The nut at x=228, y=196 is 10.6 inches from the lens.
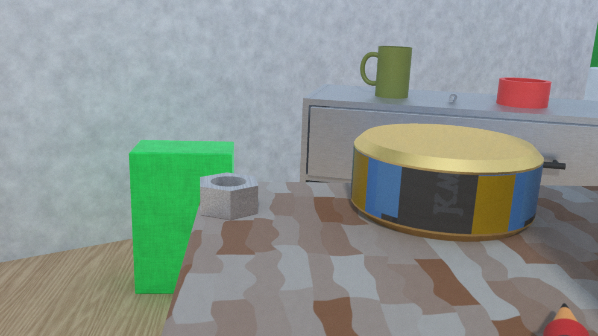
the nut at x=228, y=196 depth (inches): 10.6
